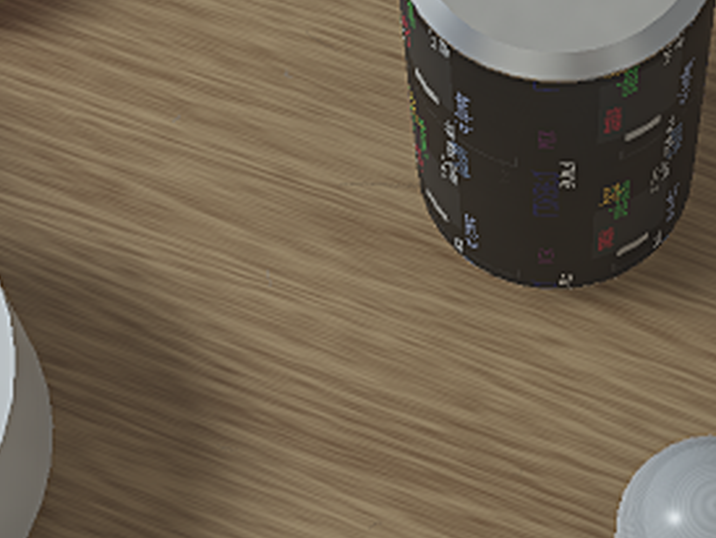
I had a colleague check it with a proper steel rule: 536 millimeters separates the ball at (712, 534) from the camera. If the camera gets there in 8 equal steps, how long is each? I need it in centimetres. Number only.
6.7

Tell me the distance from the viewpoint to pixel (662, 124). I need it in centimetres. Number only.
53.1

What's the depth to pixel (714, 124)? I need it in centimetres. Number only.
61.4

